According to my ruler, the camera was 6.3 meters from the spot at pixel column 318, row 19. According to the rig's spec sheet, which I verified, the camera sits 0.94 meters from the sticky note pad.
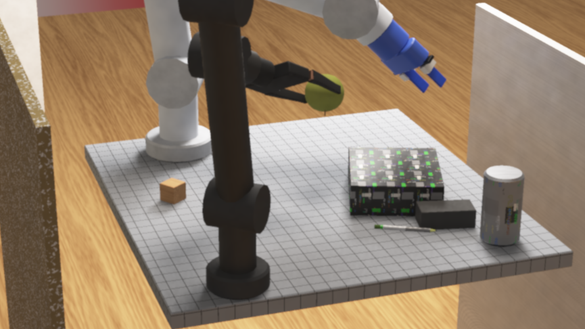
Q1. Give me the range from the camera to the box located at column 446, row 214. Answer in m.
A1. 2.1 meters.

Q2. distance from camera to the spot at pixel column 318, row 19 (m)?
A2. 6.3 meters.

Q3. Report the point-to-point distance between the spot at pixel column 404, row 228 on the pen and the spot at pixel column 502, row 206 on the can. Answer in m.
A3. 0.2 meters.

